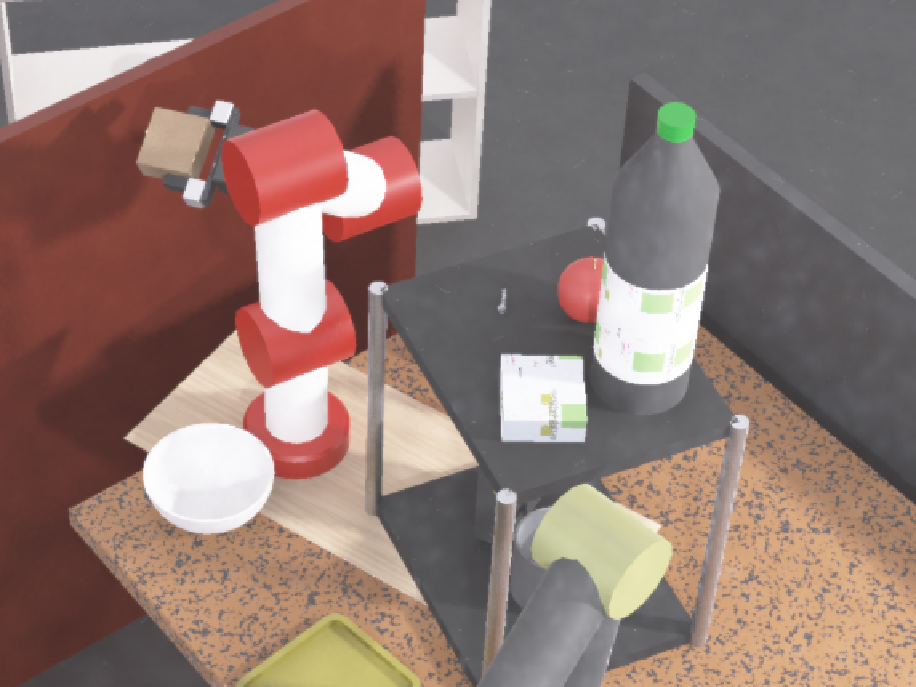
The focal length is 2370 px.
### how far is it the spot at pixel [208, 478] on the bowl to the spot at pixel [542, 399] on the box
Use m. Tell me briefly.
Estimated: 0.51m.

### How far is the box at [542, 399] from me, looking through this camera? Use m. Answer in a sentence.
The box at [542, 399] sits about 2.09m away.

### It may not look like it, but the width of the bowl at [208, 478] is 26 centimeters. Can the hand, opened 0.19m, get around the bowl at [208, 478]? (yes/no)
no

